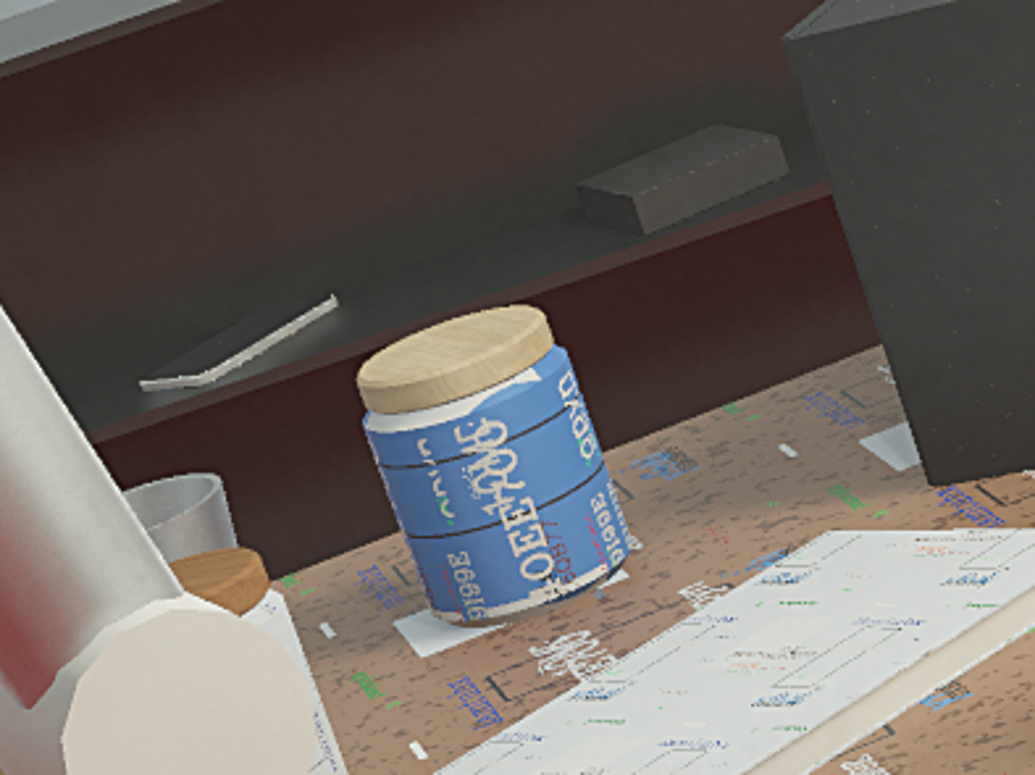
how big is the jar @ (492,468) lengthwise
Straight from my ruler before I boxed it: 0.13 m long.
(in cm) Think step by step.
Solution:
True size ≈ 13.0 cm (from the question)
So the length is 13.0 cm.
